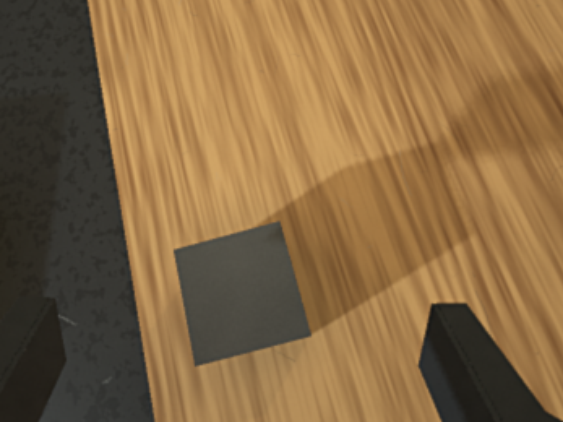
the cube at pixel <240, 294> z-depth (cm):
15.7
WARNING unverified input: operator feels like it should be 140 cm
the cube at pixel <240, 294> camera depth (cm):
15.7
